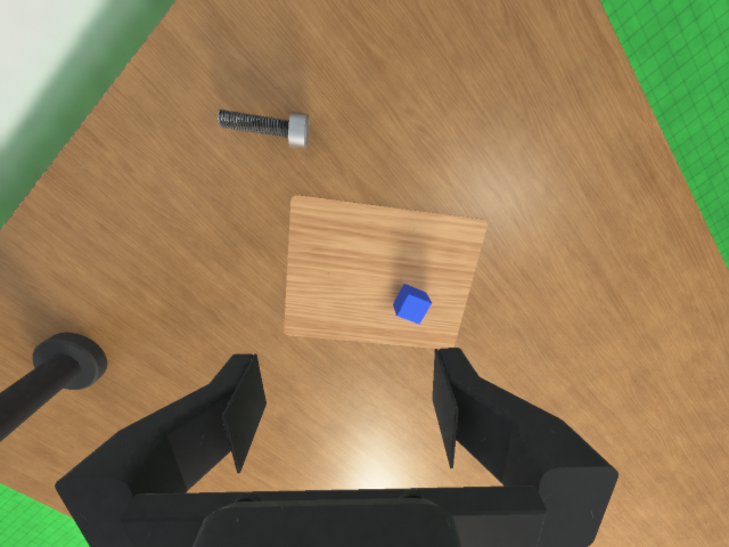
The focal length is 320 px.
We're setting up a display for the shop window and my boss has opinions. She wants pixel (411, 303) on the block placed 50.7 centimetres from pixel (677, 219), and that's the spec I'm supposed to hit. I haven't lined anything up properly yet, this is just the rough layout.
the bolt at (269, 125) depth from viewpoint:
36.1 centimetres
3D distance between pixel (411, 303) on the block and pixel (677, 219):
39.8 centimetres
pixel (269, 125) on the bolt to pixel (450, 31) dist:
23.1 centimetres
